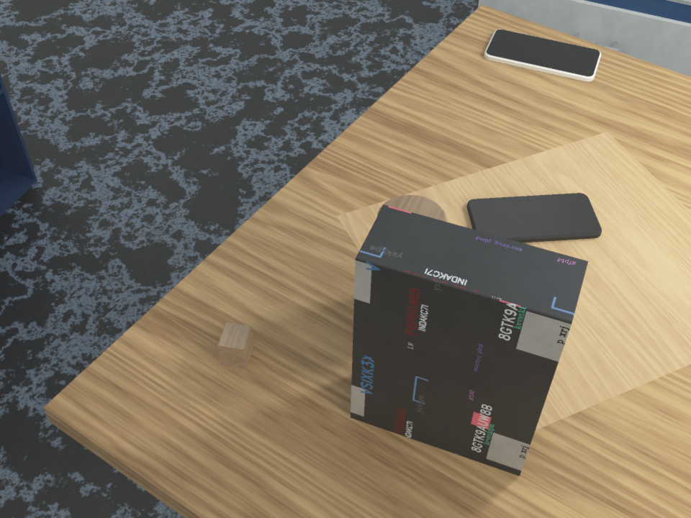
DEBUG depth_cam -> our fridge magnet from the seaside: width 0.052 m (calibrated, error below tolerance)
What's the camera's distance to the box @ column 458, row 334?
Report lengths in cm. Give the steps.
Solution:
Real size ≈ 15.7 cm
Opposite edges: (354, 302), (556, 369)
Size in the image = √((556 - 354)² + (369 - 302)²) = 213 px
Focal length ≈ 840 px
Depth = focal length · real size / size in the image = 840 · 15.7 / 213 = 61.9 cm
